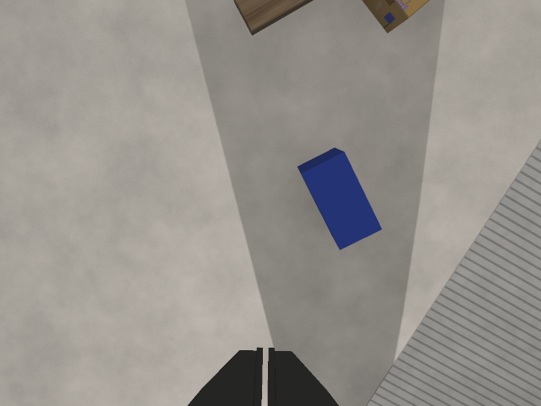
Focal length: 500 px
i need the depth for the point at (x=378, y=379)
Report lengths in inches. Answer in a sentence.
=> The scene depth at the point at (x=378, y=379) is 18.6 inches.
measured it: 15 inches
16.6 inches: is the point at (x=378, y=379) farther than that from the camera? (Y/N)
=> N
